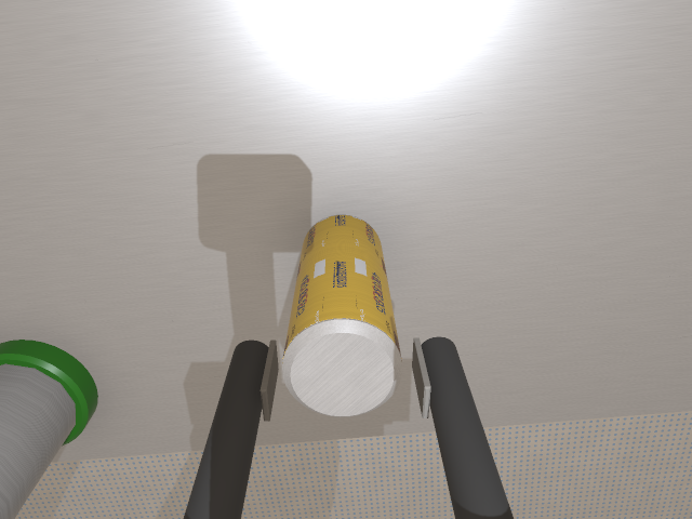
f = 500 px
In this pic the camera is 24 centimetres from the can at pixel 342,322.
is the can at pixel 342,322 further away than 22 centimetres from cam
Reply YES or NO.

YES.

